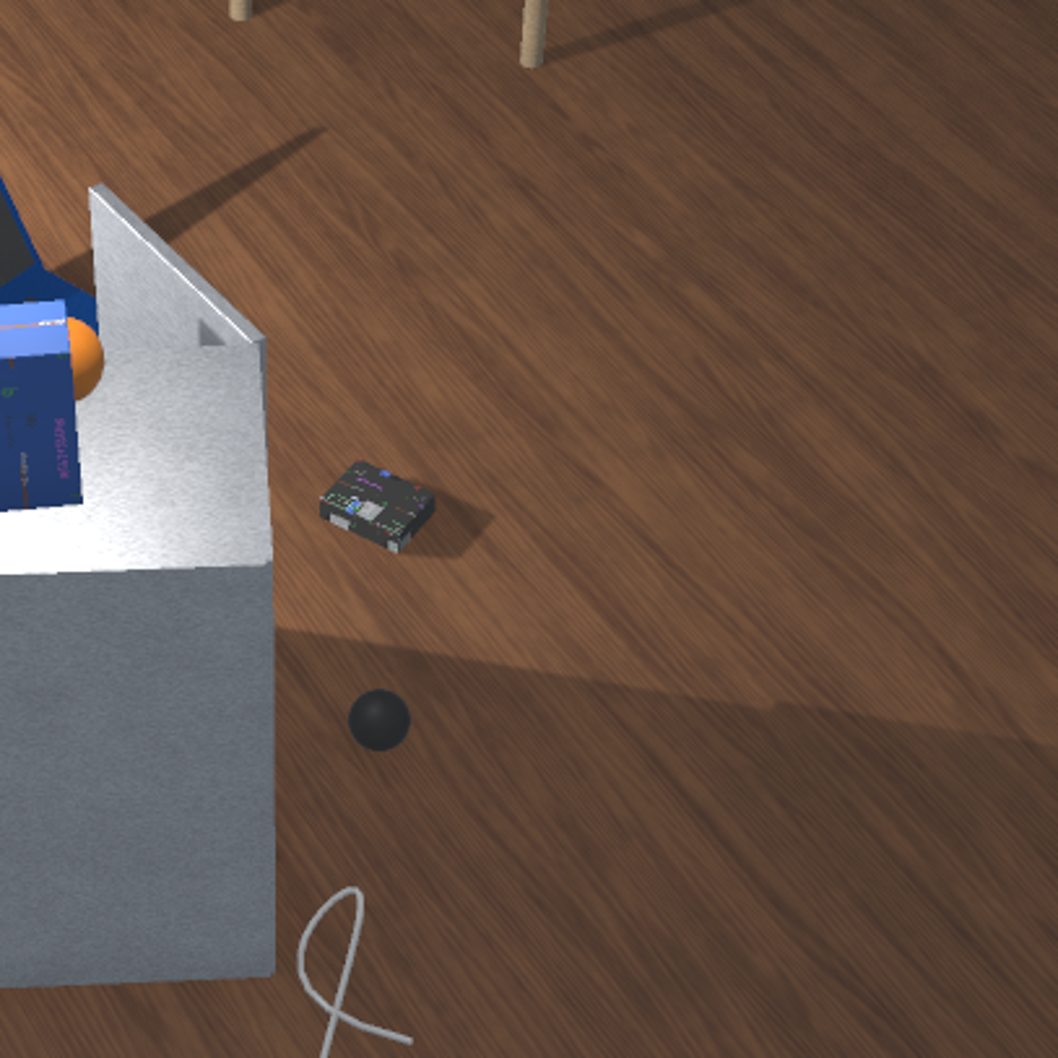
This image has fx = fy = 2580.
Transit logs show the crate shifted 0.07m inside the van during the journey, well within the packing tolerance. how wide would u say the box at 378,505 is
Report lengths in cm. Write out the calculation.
Distance from the camera ≈ 265.8 cm
Endpoints: (334, 486), (420, 525)
Size in pixels = √((420 - 334)² + (525 - 486)²) = 94 px
Real size = distance from the camera · size in pixels / focal length = 265.8 · 94 / 2580 = 9.7 cm
